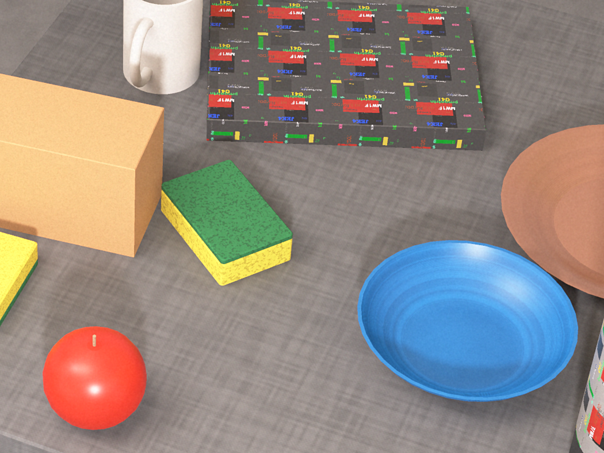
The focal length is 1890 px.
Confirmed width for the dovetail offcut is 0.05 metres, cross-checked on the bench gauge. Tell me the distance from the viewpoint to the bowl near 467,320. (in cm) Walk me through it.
True span ≈ 17.4 cm
Opposite edges: (358, 302), (577, 339)
Apparent span = √((577 − 358)² + (339 − 302)²) = 222 px
Distance = focal length × true span ÷ apparent span = 1890 × 17.4 ÷ 222 = 148.1 cm
